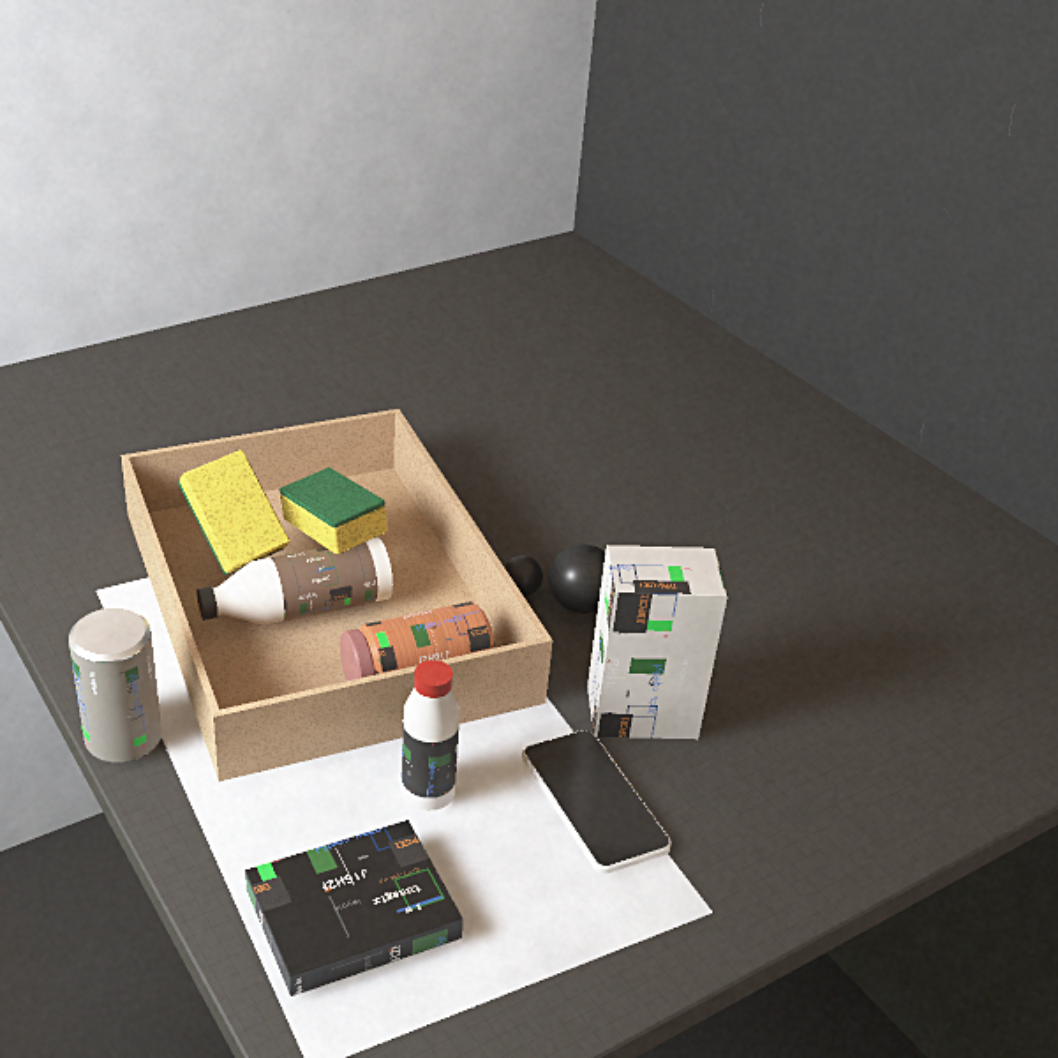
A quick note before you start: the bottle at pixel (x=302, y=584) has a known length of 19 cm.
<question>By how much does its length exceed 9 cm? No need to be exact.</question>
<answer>10 cm.</answer>
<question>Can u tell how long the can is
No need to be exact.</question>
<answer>14 cm.</answer>
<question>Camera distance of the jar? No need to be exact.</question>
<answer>130 cm.</answer>
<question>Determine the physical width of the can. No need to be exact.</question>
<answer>7 cm.</answer>
